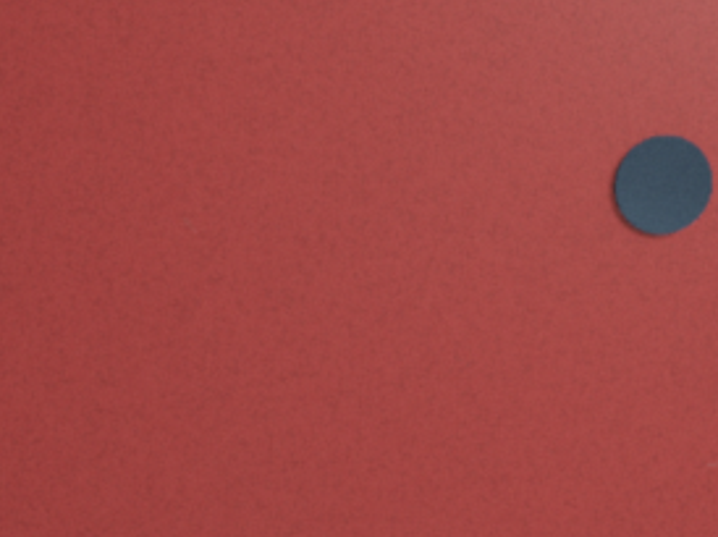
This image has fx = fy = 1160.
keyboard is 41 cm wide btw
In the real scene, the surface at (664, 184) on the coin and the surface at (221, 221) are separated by 11.2 cm, point to point.
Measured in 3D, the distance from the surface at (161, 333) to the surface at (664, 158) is 13.6 cm.
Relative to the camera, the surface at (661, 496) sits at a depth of 30.7 cm.
